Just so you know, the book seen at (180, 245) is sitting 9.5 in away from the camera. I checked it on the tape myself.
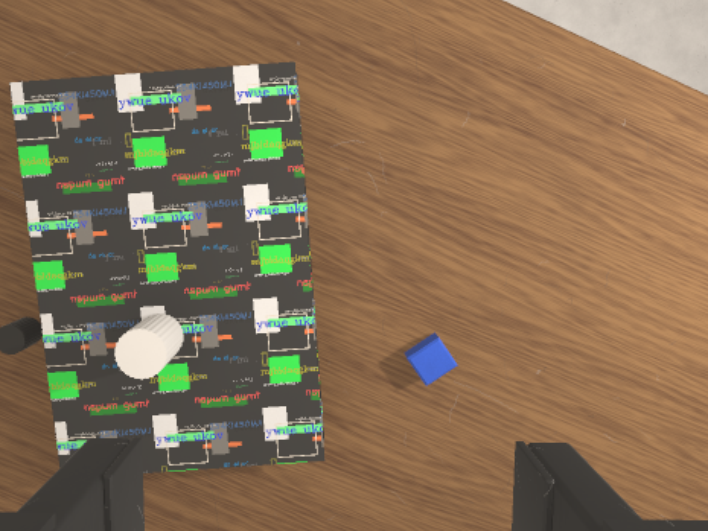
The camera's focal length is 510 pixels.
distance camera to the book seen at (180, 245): 9.5 in
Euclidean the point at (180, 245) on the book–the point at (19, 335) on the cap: 3.7 in
